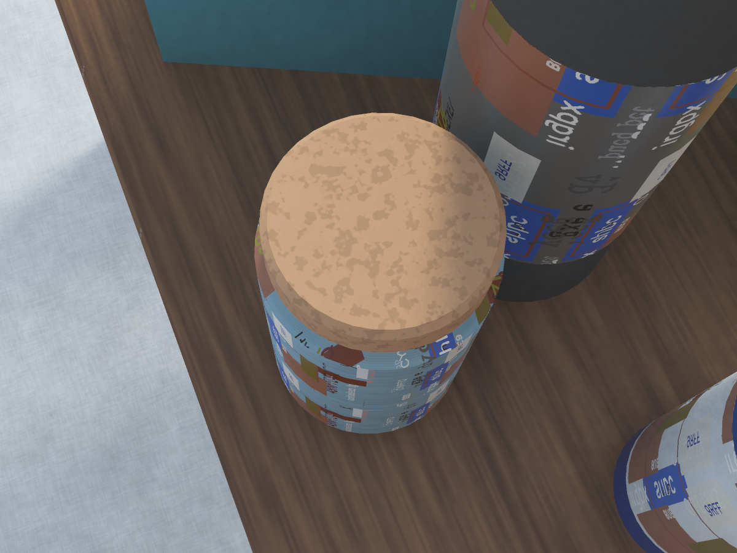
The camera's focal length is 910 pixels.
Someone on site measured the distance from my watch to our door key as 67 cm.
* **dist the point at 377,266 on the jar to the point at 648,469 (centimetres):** 12.3
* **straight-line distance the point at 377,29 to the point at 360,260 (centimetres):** 15.2
